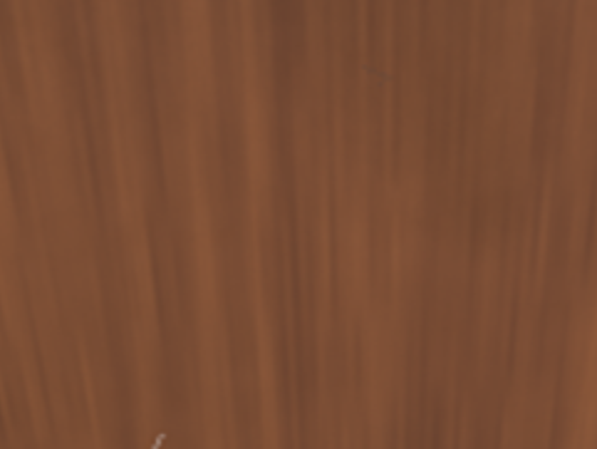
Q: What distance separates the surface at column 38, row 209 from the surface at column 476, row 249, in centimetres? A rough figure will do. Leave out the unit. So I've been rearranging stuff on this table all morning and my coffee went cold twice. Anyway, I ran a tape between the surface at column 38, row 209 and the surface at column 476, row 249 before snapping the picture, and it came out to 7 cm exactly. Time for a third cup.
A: 7
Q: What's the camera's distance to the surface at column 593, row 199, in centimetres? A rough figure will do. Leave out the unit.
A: 18
